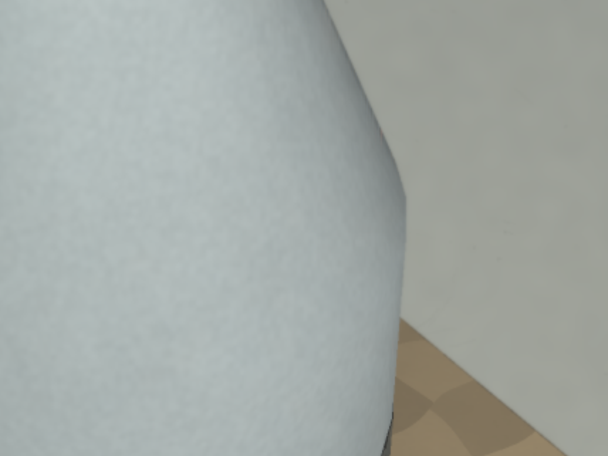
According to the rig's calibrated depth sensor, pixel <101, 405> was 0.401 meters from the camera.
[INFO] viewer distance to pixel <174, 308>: 0.401 meters
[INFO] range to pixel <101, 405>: 0.401 meters
